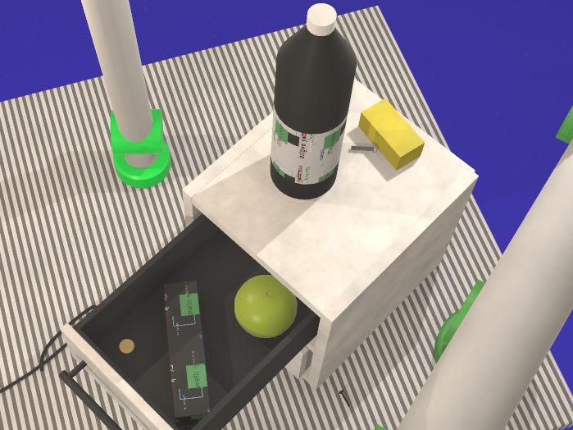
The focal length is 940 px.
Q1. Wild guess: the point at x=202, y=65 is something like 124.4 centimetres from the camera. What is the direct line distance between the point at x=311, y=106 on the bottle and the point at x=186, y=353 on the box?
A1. around 37.3 centimetres

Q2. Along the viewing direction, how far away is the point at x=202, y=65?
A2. around 164.6 centimetres

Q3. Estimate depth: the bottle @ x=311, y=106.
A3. around 103.6 centimetres

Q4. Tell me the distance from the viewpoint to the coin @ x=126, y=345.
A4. around 124.4 centimetres

